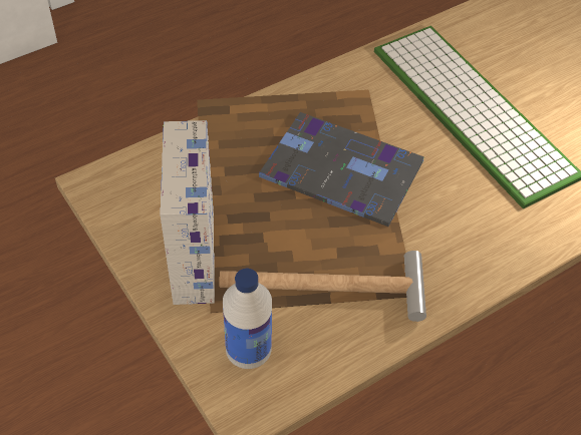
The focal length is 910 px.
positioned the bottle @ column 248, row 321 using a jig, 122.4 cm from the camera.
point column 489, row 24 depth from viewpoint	181.3 cm.
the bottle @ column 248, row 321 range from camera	122.4 cm.
